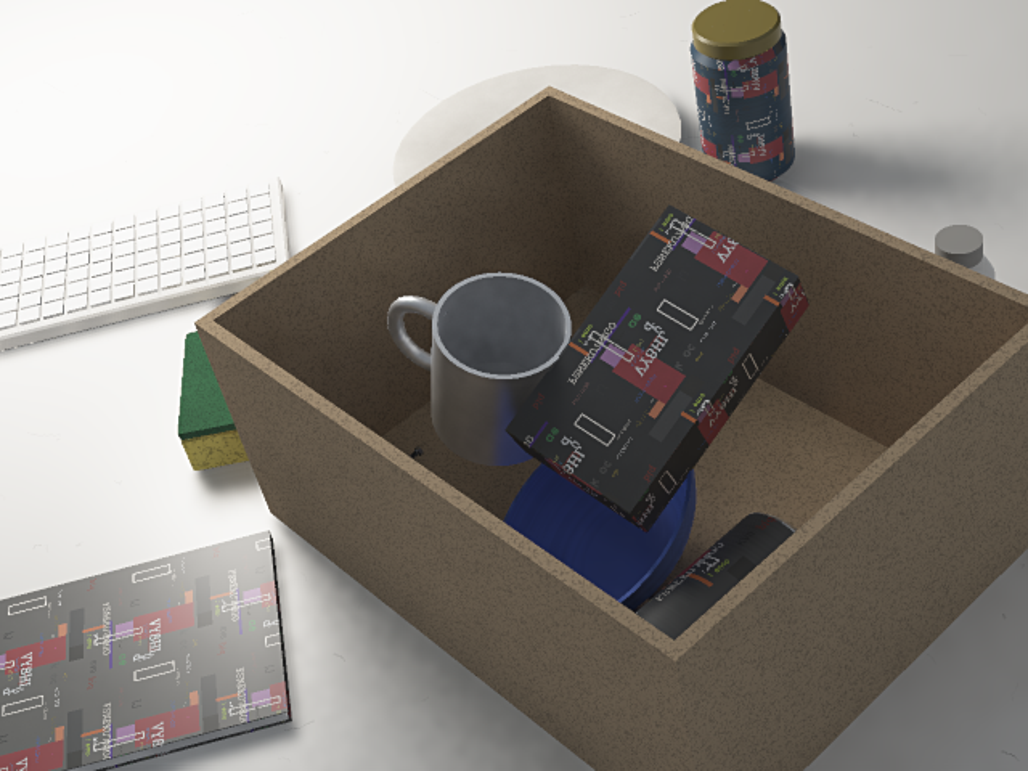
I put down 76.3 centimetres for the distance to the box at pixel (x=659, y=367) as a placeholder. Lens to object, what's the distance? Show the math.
Actual size ≈ 9.9 cm
Opposite edges: (591, 313), (731, 413)
Size in pixels = √((731 - 591)² + (413 - 313)²) = 172 px
Focal length ≈ 1670 px
Distance from the camera = focal length × actual size / size in pixels = 1670 × 9.9 / 172 = 96.1 cm
